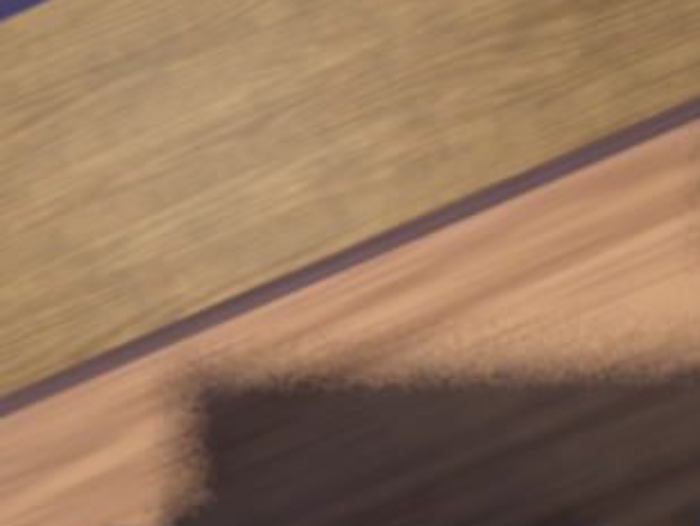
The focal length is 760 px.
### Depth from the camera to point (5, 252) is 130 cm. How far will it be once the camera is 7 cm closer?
123 cm.

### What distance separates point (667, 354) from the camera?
~12.5 cm.

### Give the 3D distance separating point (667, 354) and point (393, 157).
~112.8 cm.

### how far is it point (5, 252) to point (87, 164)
~20.3 cm.

